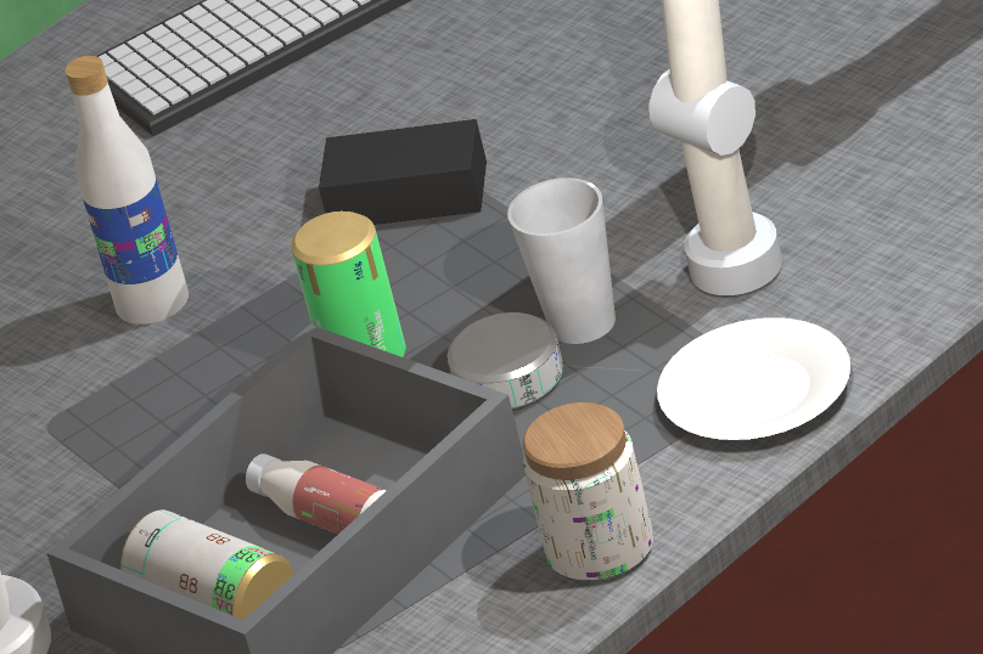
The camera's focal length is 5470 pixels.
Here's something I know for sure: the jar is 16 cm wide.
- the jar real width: 16 cm.
